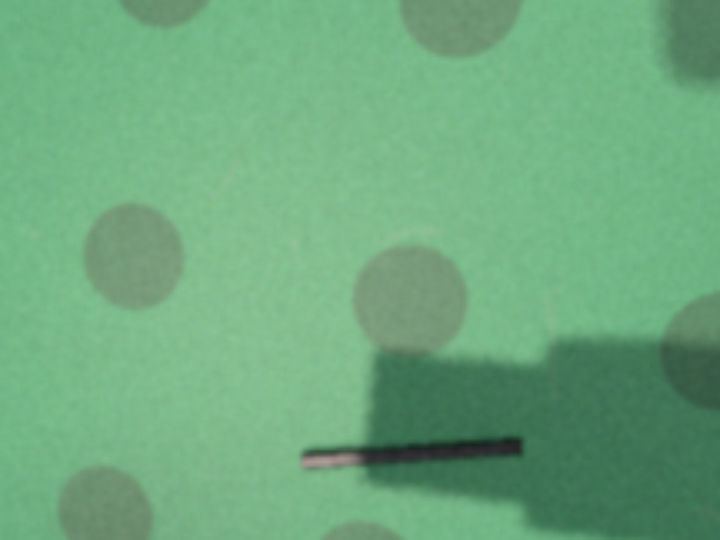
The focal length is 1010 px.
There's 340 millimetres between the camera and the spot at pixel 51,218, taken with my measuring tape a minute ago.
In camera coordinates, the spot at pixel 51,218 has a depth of 340 millimetres.
